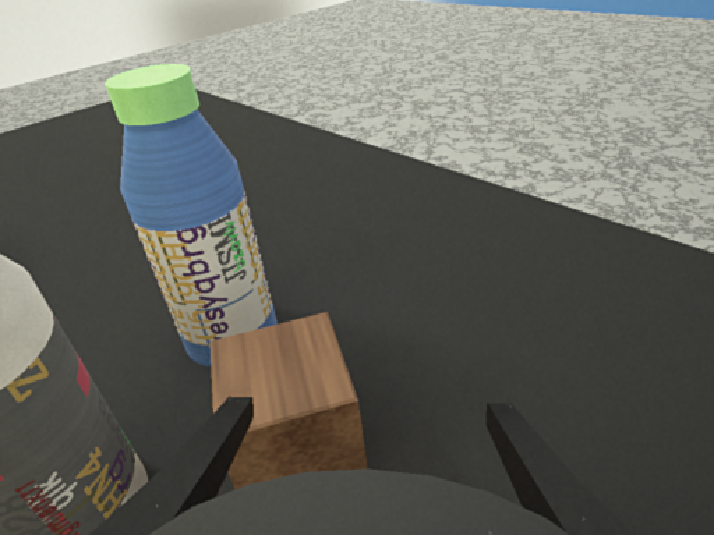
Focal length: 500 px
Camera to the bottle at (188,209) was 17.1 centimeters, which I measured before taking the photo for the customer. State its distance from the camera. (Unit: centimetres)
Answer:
17.1 centimeters
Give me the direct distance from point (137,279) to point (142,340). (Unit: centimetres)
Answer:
roughly 5.3 centimeters
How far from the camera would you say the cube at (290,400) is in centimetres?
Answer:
roughly 14.5 centimeters
